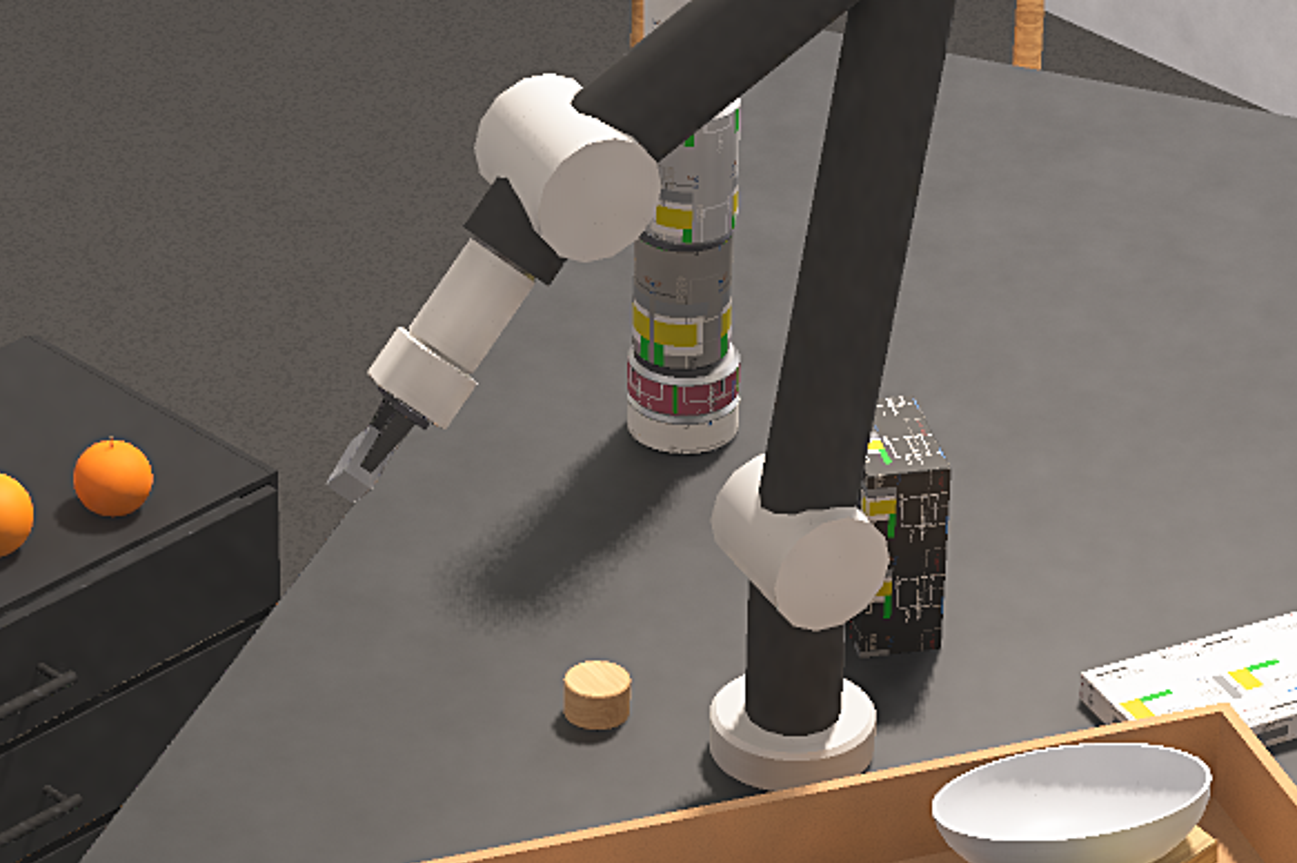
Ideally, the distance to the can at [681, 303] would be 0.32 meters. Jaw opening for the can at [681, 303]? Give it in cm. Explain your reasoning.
Depth ≈ 430.2 cm
Opposite edges: (635, 298), (731, 301)
Span in the image = √((731 - 635)² + (301 - 298)²) = 96 px
Focal length ≈ 5750 px
True span = depth × span in the image / focal length = 430.2 × 96 / 5750 = 7.2 cm
